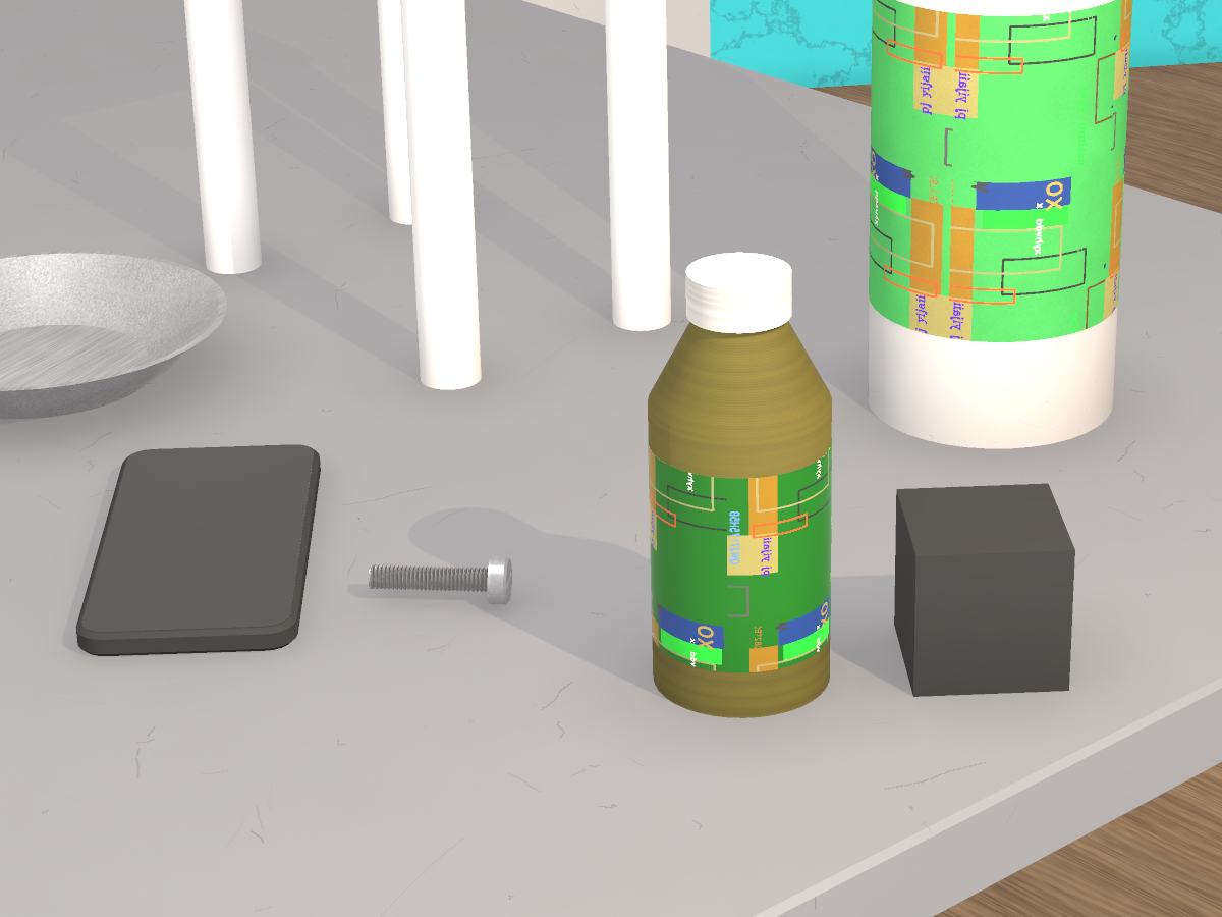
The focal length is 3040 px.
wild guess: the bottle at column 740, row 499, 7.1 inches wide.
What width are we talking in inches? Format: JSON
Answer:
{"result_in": 2.1}
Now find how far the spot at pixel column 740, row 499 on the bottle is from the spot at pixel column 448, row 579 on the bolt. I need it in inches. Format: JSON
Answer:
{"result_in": 5.3}
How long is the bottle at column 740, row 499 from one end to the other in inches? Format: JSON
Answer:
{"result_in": 5.3}
